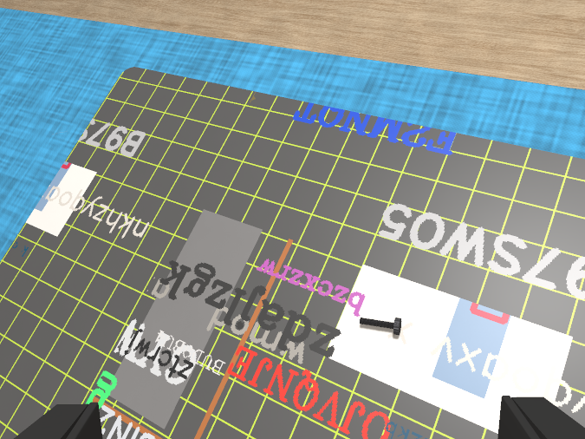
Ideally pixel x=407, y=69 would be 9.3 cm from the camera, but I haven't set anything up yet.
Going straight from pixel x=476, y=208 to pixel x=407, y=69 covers 12.3 cm.
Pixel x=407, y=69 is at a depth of 36.6 cm.
